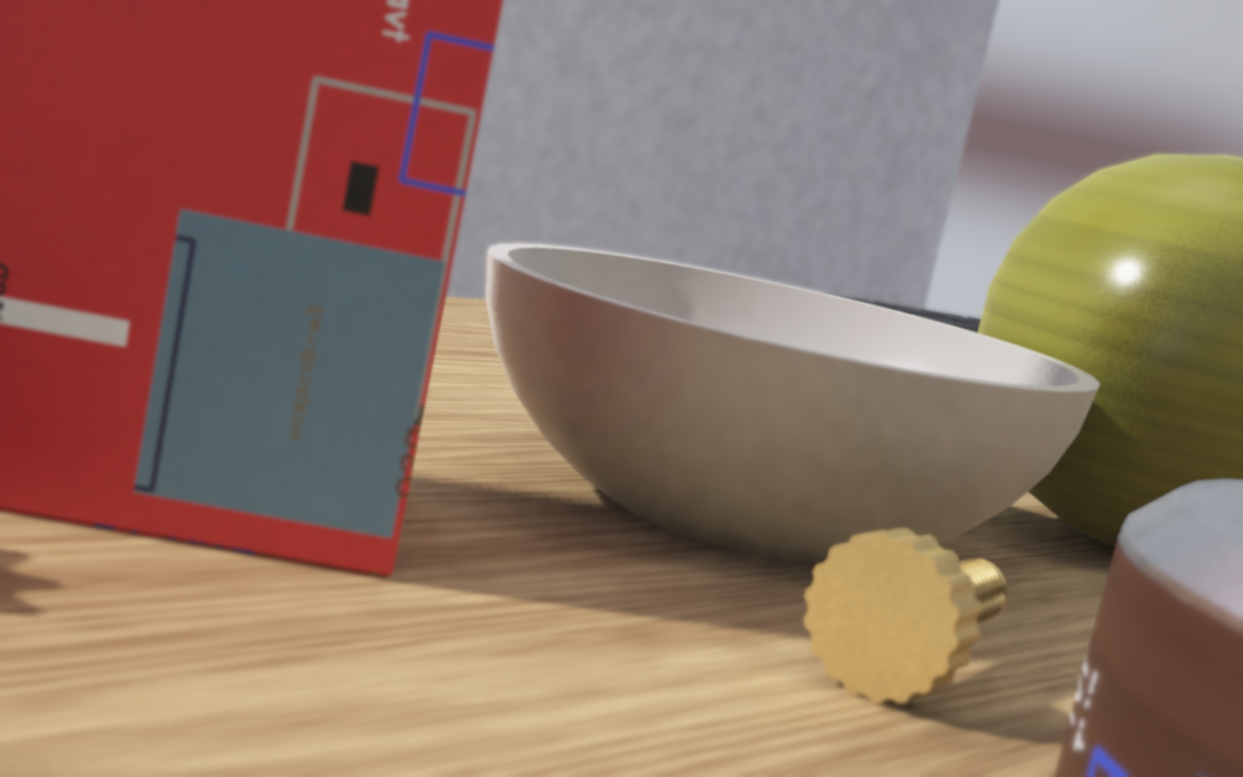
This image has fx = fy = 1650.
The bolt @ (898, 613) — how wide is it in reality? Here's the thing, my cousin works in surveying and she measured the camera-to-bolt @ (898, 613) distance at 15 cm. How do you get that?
Distance ≈ 15.0 cm (from the question)
Endpoints: (814, 580), (970, 650)
Size in the image = √((970 - 814)² + (650 - 580)²) = 171 px
Actual size = distance · size in the image / focal length = 15.0 · 171 / 1650 = 1.6 cm
